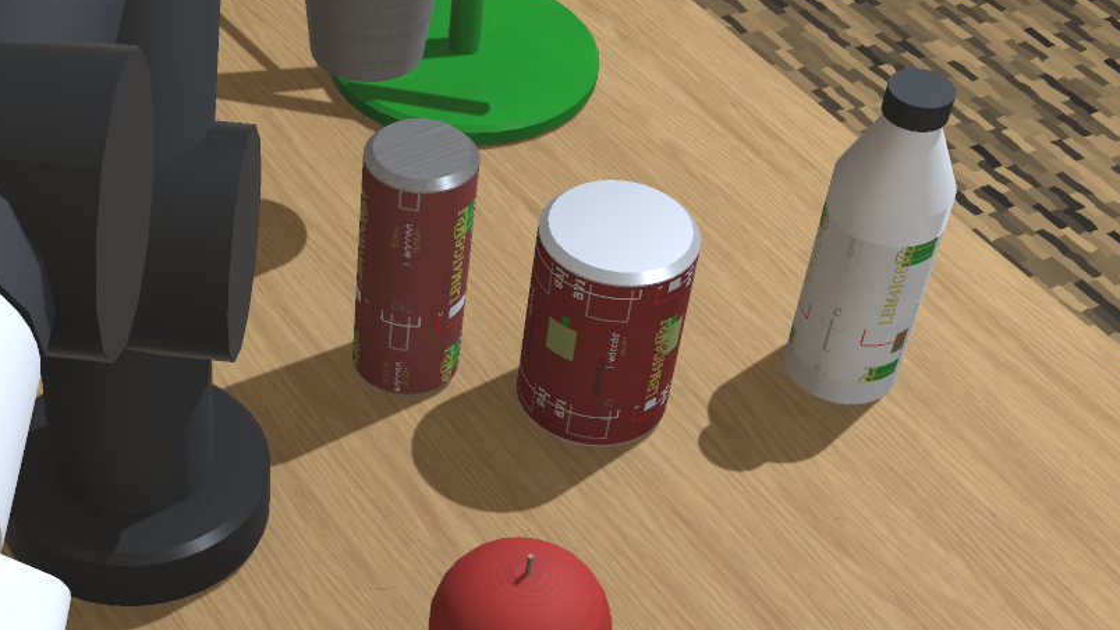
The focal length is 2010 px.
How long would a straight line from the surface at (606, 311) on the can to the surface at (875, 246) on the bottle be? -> ~132 mm
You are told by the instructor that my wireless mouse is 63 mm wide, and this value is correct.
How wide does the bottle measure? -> ~55 mm
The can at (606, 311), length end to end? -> ~125 mm
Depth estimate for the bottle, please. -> ~923 mm
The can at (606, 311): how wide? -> ~72 mm
